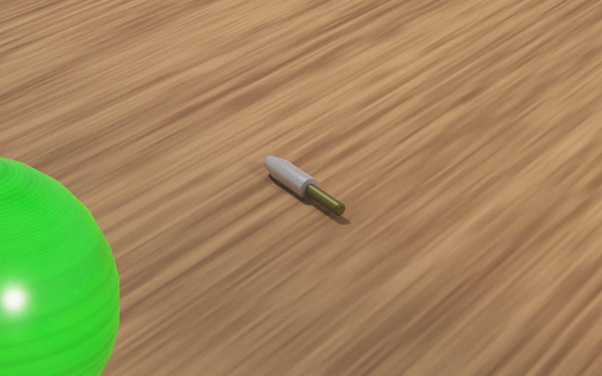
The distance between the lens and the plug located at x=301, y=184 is 0.521 metres.
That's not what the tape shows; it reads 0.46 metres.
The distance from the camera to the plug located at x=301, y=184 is 0.46 metres.
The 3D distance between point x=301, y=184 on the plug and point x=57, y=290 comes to 0.153 metres.
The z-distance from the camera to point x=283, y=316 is 0.399 metres.
